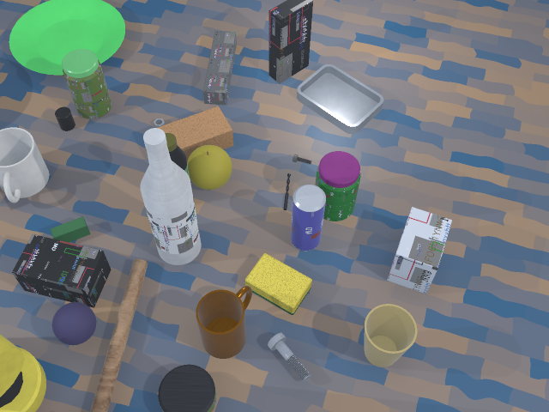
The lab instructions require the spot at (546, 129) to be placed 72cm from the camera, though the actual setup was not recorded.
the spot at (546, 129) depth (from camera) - 128cm
